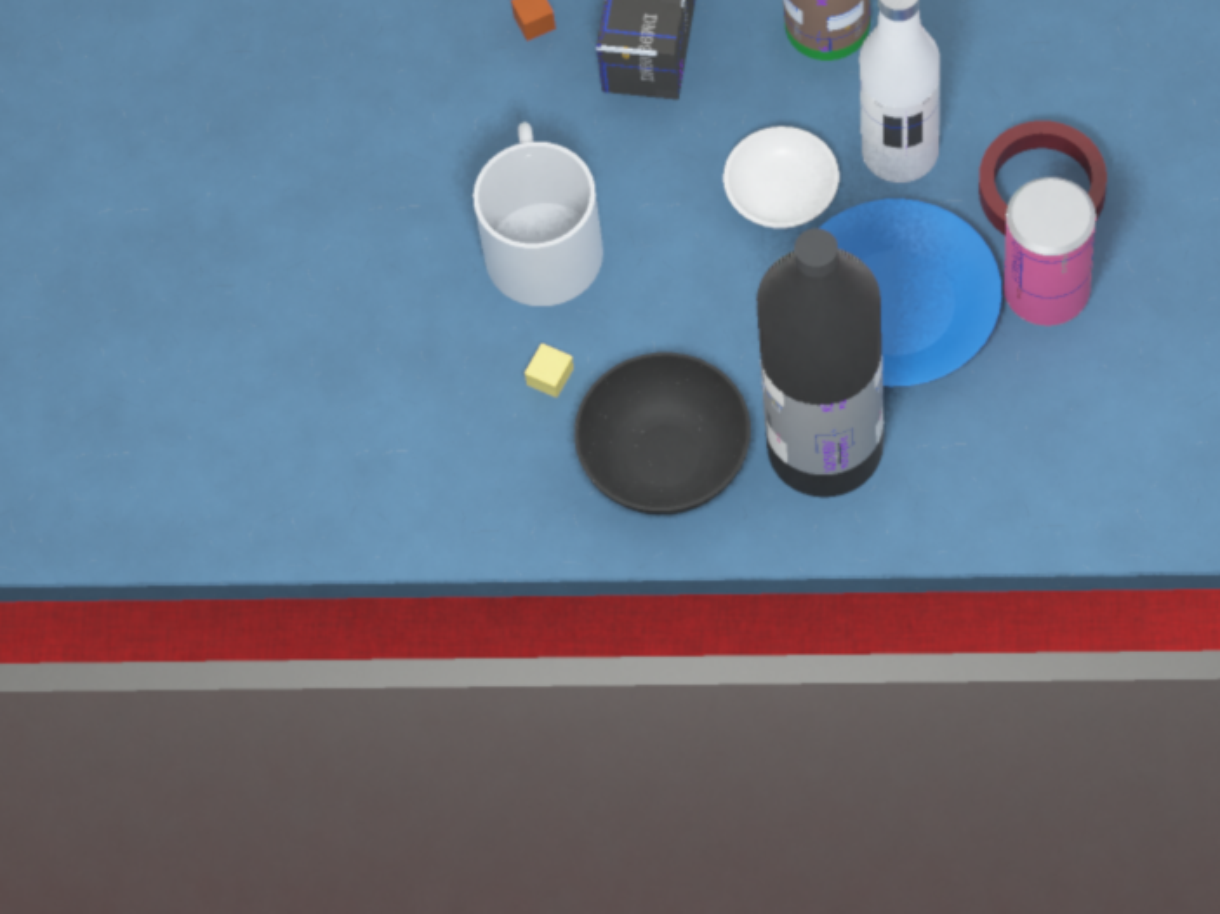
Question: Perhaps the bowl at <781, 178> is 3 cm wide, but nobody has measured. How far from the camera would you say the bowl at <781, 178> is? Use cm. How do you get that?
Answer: True size ≈ 8.6 cm
Endpoints: (725, 177), (836, 177)
Size in the image = 836 − 725 = 111 px
Focal length ≈ 4310 px
Distance = focal length × true size ÷ size in the image = 4310 × 8.6 ÷ 111 = 333.9 cm
